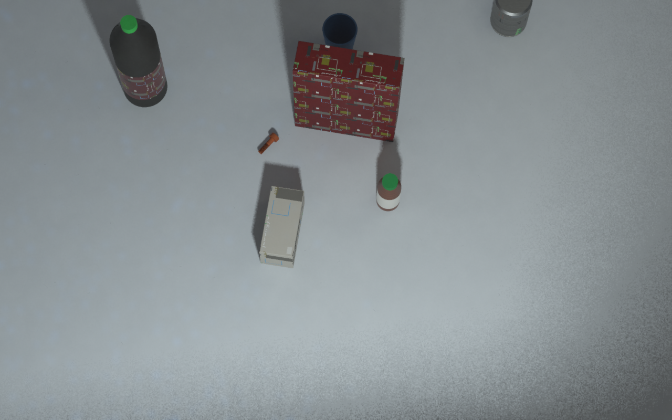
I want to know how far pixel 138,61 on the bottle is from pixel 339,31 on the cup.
0.44 meters

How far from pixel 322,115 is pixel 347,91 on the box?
0.16 meters

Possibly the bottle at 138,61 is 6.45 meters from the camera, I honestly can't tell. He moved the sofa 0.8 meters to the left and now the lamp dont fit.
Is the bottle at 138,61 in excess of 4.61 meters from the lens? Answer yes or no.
No

